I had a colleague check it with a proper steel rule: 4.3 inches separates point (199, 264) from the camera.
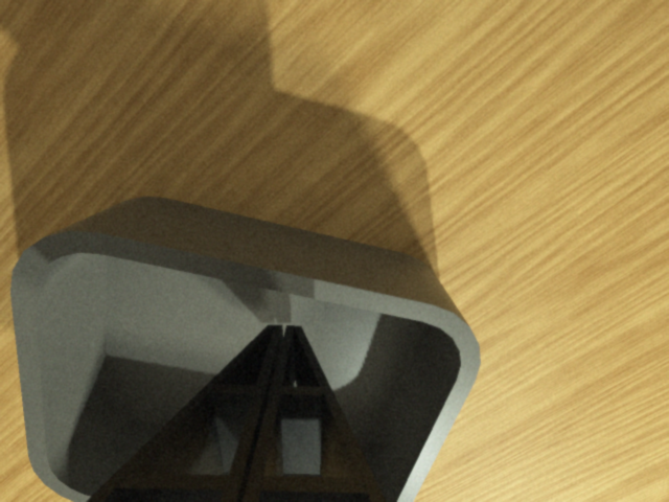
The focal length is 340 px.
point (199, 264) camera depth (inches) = 4.3
